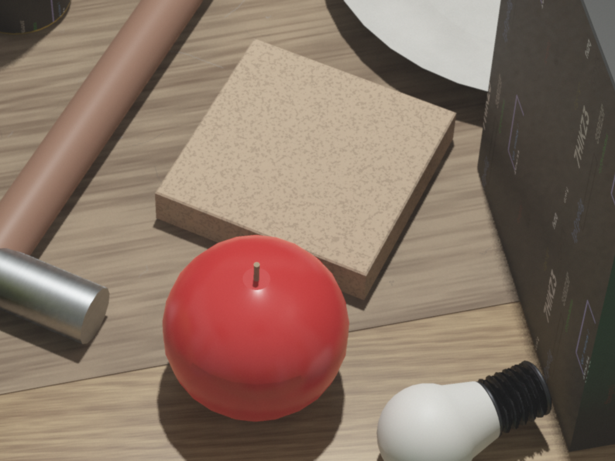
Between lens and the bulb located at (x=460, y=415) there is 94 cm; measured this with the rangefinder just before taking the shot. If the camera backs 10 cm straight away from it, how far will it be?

104 cm

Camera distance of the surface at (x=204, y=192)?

102.8 cm

